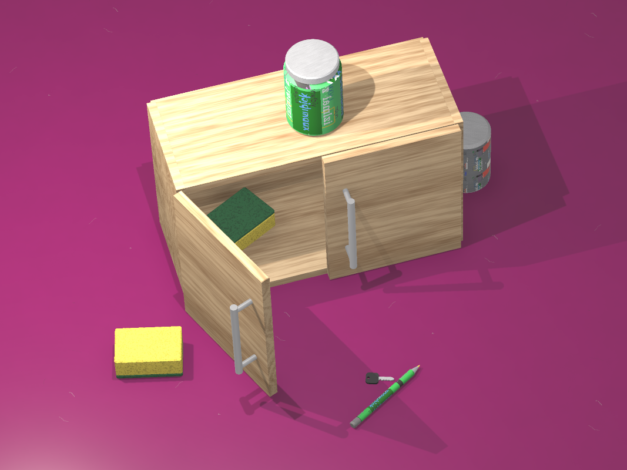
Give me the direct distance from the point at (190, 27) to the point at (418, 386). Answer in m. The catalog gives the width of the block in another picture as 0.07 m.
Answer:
0.79 m
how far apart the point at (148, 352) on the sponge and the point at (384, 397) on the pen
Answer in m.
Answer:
0.35 m
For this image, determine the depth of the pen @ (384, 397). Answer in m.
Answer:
4.69 m
